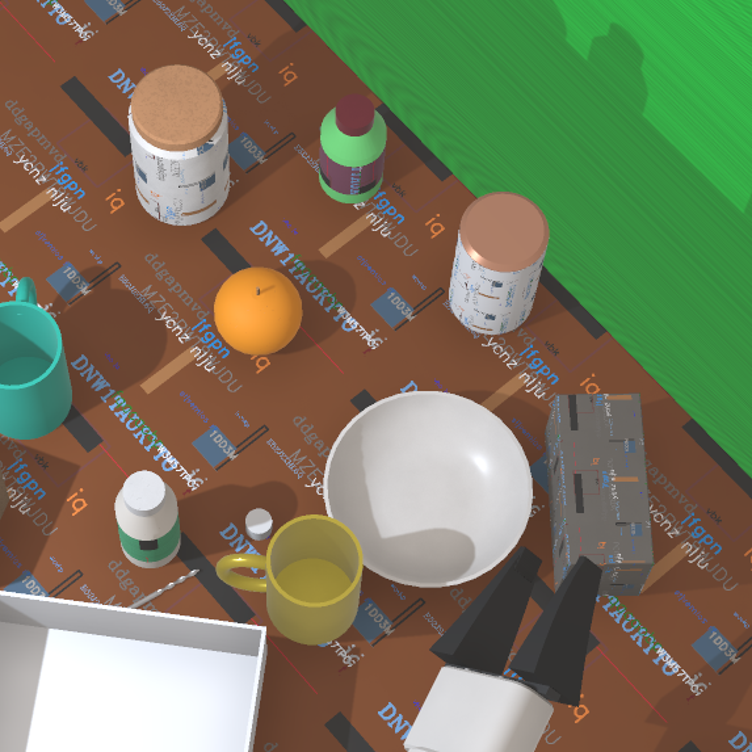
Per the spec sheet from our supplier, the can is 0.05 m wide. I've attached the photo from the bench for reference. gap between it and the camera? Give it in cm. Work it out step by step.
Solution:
Physical span ~ 5.0 cm (as stated)
Opposite edges: (454, 256), (540, 270)
Span in the image = sqrt((540 - 454)**2 + (270 - 256)**2) = 87 px
Focal length ~ 2360 px
Distance from the camera = focal length * physical span / span in the image = 2360 * 5.0 / 87 = 135.6 cm
